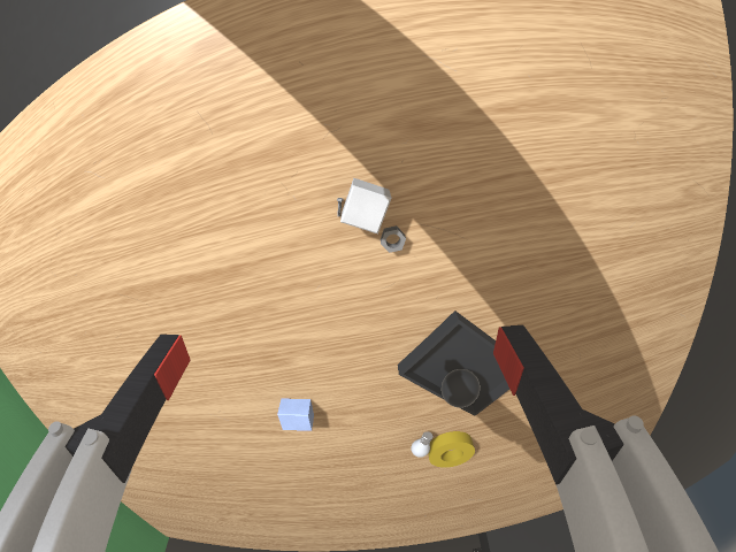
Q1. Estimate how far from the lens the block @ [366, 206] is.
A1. About 26.1cm.

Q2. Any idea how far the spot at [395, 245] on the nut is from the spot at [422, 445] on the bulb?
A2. About 27.6cm.

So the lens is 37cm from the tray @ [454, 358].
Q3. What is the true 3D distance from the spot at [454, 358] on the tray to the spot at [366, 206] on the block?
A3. About 20.3cm.

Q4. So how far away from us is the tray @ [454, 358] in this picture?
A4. 37cm.

